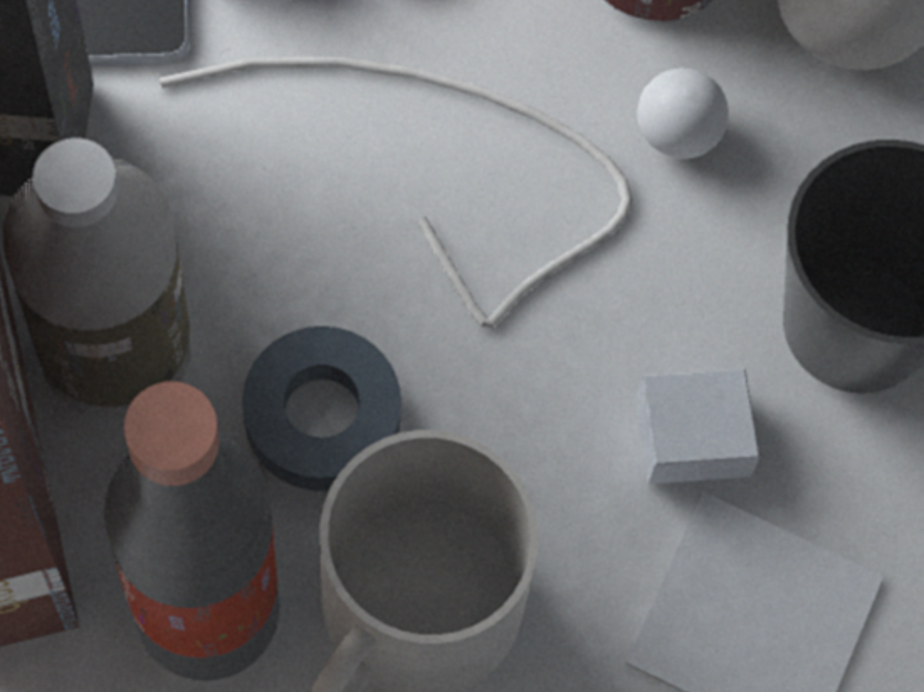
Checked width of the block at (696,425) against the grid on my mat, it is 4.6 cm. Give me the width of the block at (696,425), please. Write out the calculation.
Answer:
Real size ≈ 4.6 cm (given)
So the width is 4.6 cm.
